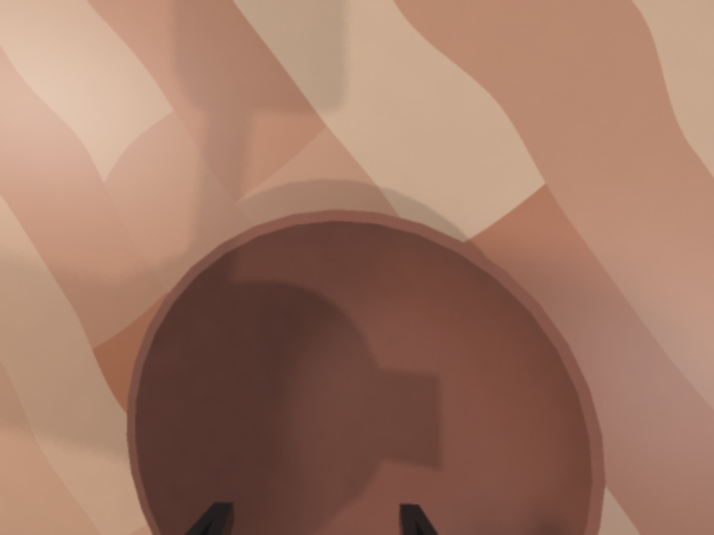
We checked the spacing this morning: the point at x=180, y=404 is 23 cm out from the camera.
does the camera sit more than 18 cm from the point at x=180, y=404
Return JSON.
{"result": true}
